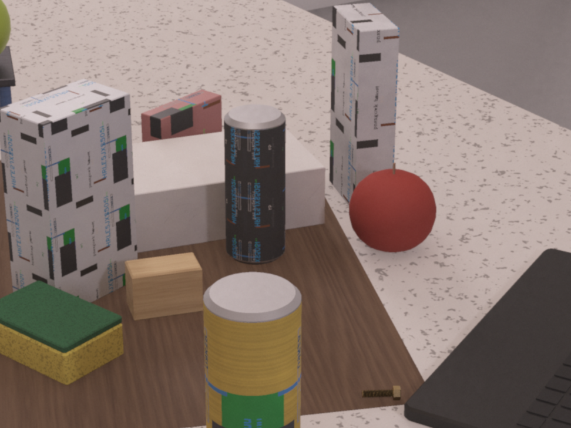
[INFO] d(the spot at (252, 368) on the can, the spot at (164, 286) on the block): 235 mm
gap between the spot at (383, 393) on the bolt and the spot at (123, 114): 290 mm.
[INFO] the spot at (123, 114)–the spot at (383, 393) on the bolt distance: 290 mm
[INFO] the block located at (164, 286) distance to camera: 1076 mm
